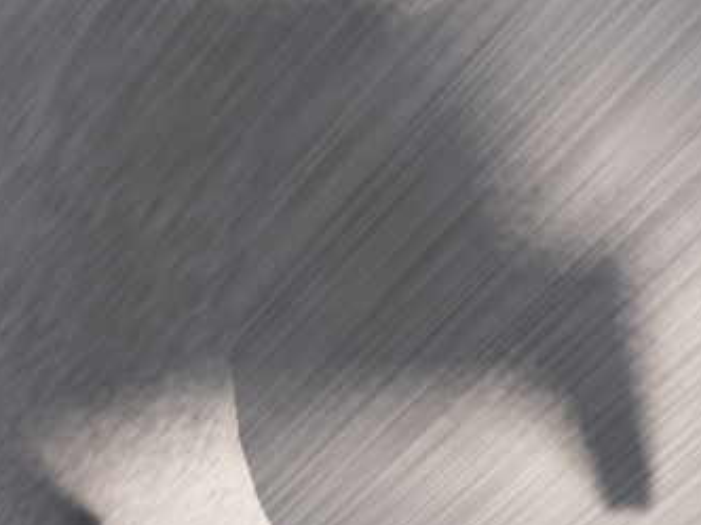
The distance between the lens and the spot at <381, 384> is 12.4 cm.
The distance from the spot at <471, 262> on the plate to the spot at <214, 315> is 4.4 cm.
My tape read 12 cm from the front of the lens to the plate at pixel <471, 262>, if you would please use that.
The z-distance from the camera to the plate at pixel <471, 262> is 12 cm.
